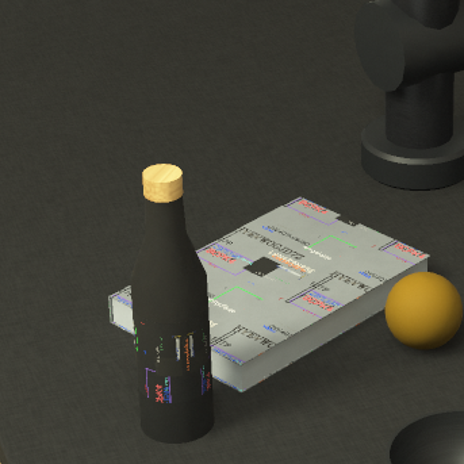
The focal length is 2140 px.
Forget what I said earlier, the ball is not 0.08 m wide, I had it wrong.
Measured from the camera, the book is 1.87 m away.
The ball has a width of 0.06 m.
